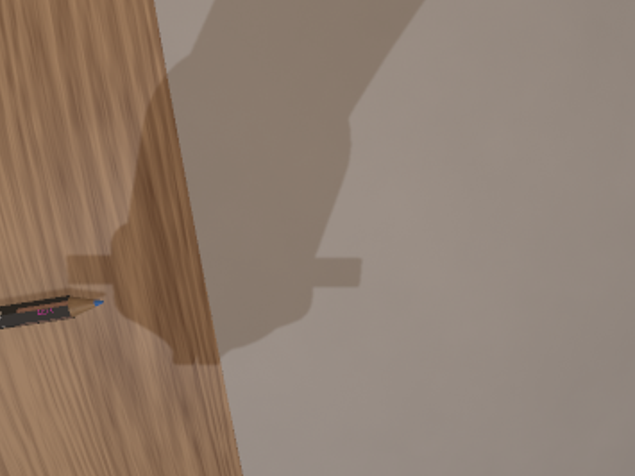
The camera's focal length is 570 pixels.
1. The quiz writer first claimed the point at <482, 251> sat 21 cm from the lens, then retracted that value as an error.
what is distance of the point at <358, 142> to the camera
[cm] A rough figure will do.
20 cm
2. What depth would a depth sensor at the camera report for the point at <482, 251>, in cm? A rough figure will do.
22 cm
